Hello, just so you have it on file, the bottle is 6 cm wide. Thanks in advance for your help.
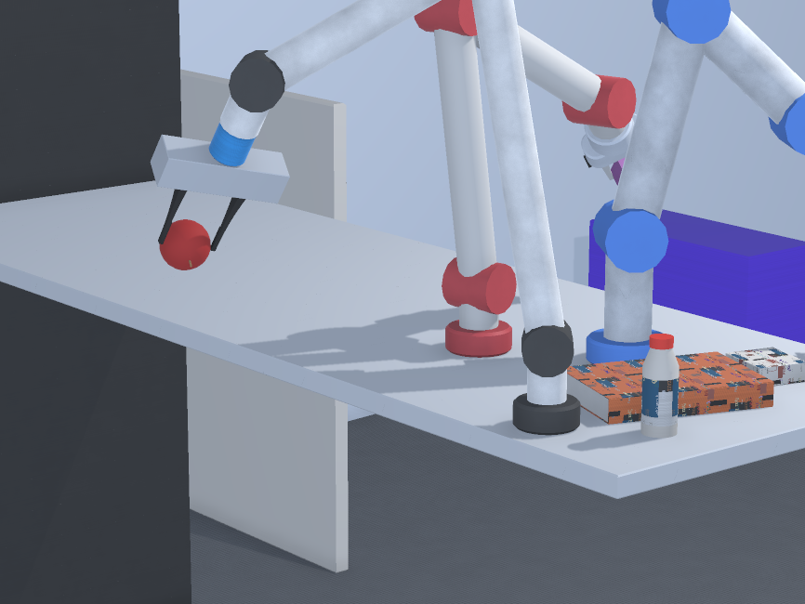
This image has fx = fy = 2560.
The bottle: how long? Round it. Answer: 18 cm
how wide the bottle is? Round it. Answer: 6 cm
